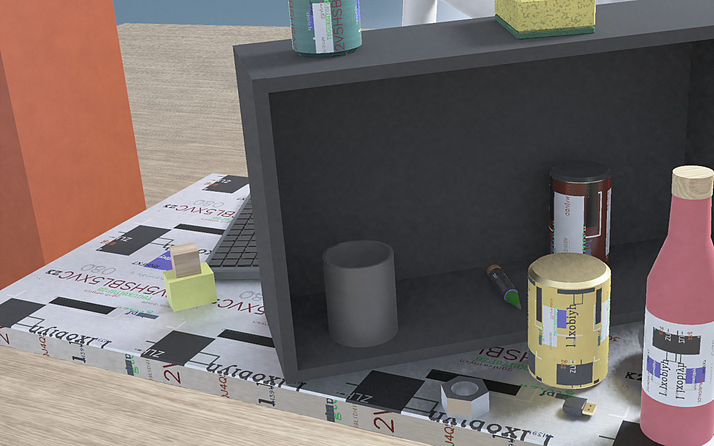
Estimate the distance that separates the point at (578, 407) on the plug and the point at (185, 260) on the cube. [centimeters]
47 centimeters
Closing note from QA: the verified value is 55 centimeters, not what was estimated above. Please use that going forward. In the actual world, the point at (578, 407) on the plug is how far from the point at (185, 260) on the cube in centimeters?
55 centimeters
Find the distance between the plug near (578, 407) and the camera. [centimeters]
97 centimeters
